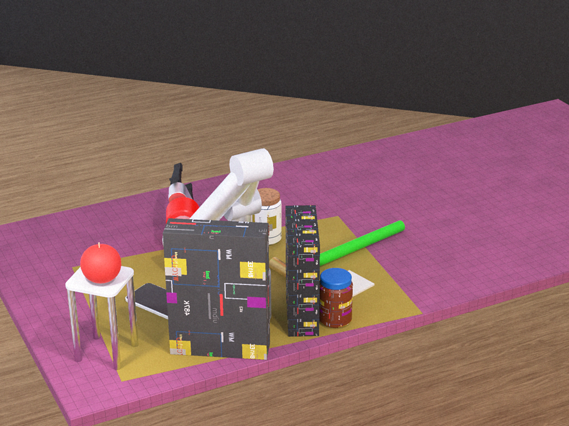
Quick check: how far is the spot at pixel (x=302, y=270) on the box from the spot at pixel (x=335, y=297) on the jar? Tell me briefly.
Straight line: 0.1 m.

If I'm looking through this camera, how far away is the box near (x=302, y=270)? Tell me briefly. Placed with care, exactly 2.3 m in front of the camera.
Depth: 2.3 m.

